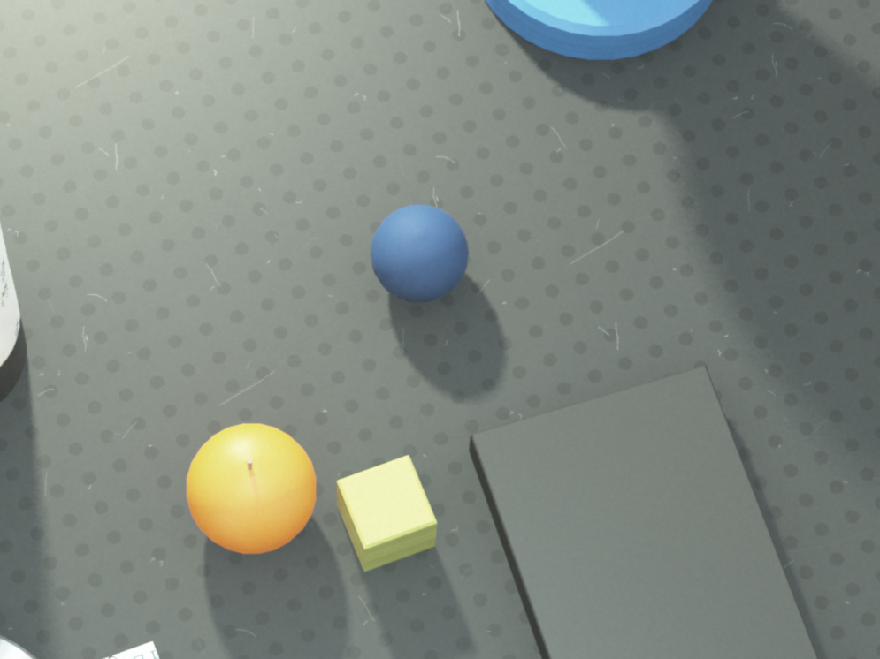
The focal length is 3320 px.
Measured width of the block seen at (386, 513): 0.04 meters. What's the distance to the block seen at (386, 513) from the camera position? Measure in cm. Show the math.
Physical size = 4.0 cm (as stated)
Edge pixels: (347, 527), (427, 498)
Apparent size = sqrt((427 - 347)^2 + (527 - 498)^2) = 85 px
Distance from the camera = focal length * physical size / apparent size = 3320 * 4.0 / 85 = 156.2 cm
